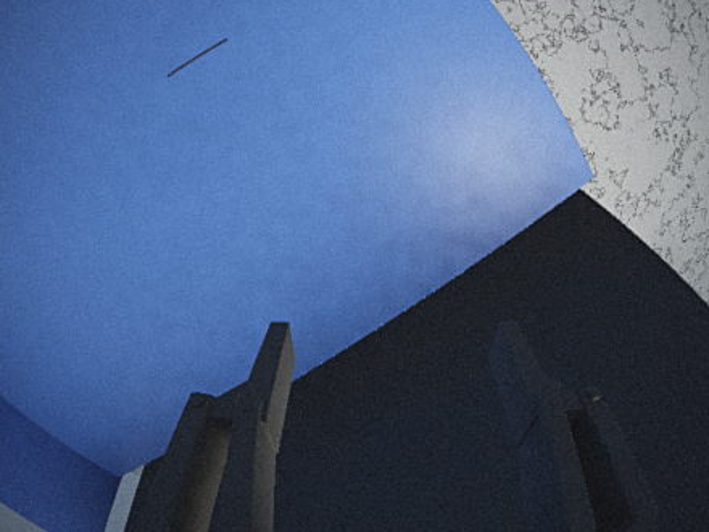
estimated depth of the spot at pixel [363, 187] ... 407mm
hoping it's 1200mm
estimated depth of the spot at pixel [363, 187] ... 407mm
